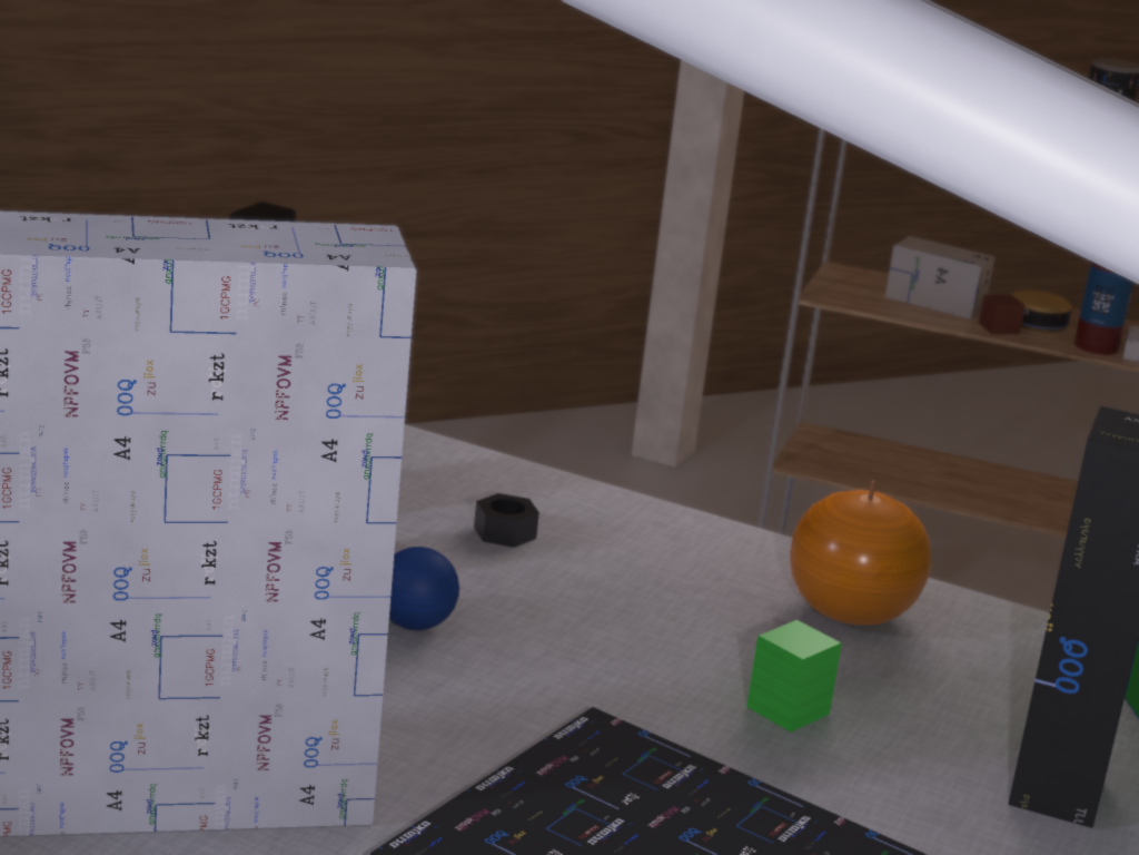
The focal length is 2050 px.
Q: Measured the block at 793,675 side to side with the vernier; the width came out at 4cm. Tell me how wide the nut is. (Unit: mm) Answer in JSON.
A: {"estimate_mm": 35}
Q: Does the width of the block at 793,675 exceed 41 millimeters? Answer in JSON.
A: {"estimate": false}
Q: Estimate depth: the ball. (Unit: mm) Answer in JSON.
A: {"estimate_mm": 1001}
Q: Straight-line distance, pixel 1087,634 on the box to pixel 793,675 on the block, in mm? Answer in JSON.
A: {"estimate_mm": 142}
